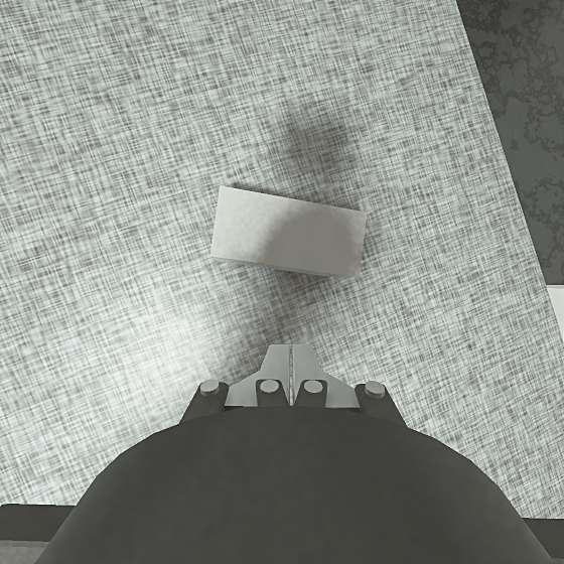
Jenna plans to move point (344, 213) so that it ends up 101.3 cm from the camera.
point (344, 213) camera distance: 19.7 cm
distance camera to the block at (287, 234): 19 cm
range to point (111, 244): 20.9 cm
